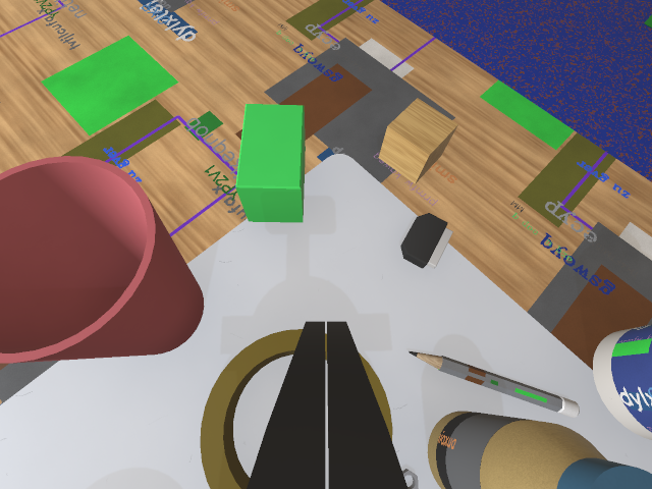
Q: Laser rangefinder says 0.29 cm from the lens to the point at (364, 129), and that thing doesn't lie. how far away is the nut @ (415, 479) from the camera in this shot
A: 0.19 metres.
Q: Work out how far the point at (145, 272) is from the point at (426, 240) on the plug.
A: 0.18 metres.
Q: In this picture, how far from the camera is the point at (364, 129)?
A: Roughly 0.29 metres. The 0.29 cm figure must have the wrong number or unit.
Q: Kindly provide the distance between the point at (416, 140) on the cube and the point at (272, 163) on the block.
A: 0.1 metres.
